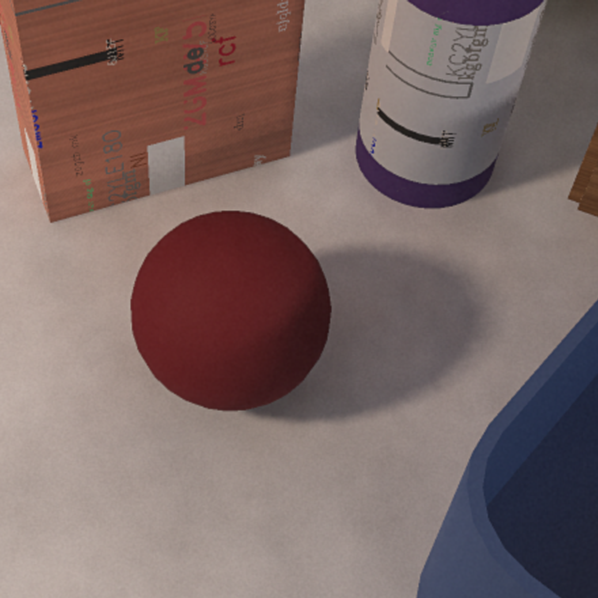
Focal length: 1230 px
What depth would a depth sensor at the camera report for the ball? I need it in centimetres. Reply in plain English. The range from the camera to the ball is 37.7 cm.
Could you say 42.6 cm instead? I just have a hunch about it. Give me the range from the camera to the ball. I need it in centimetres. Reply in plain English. The depth of the ball is 37.7 cm.
